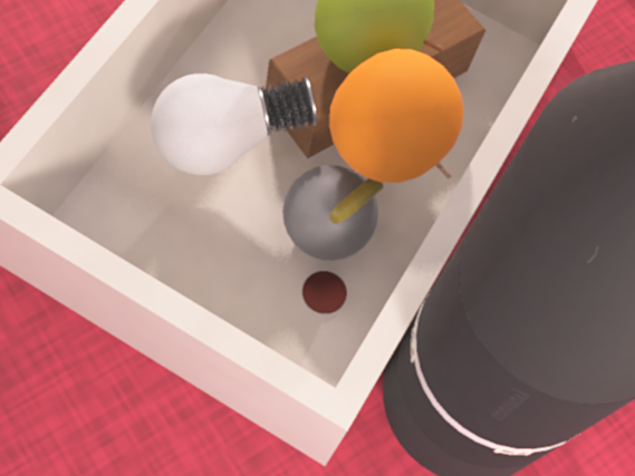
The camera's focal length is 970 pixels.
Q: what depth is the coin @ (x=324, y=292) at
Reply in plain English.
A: 502 mm.
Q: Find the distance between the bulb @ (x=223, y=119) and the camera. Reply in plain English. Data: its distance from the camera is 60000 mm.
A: Roughly 461 mm. The 60000 mm figure must have the wrong number or unit.
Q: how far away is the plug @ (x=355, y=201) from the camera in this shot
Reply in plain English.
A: 466 mm from the camera.
